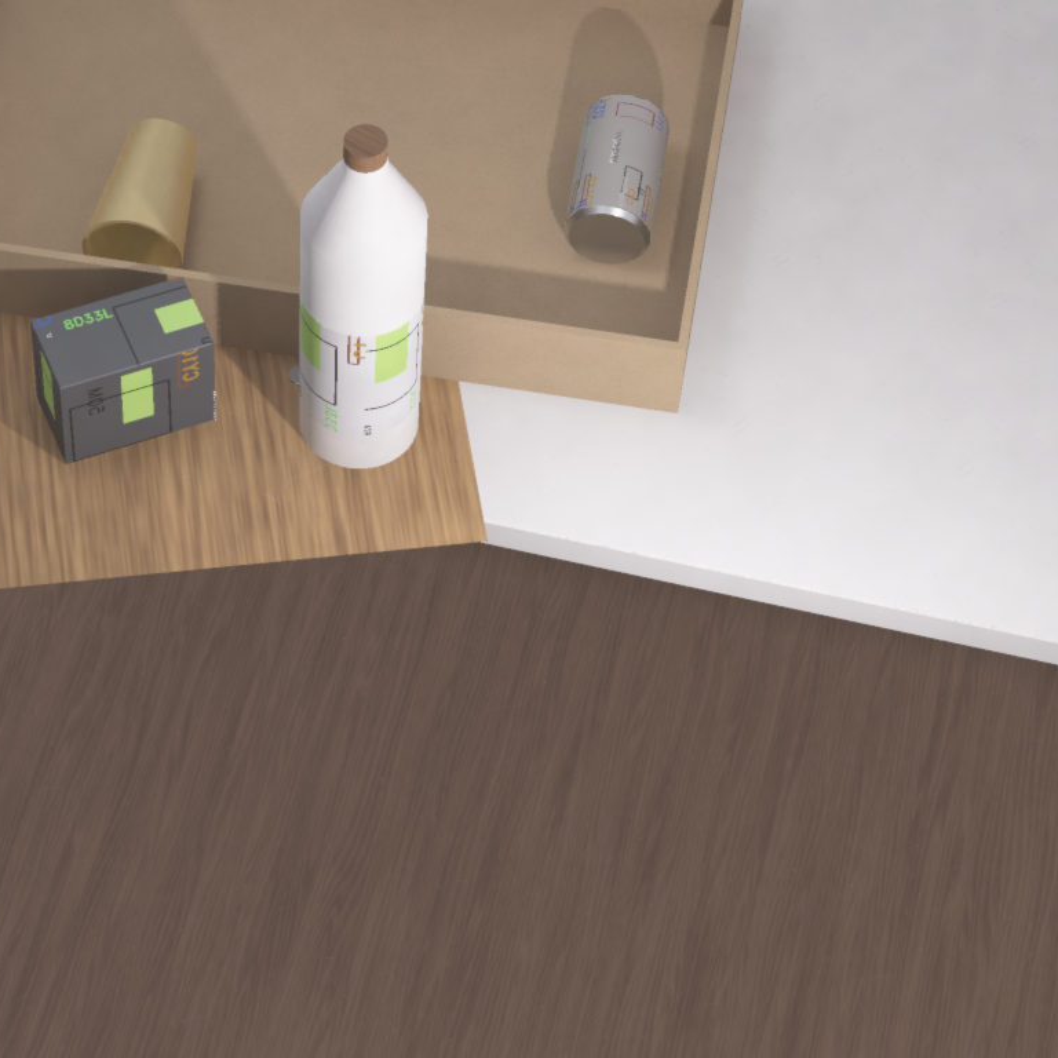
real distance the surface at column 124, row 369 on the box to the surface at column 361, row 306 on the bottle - 20 cm
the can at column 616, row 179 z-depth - 282 cm
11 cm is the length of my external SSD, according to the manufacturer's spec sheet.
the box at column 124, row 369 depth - 268 cm
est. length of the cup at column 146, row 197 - 11 cm
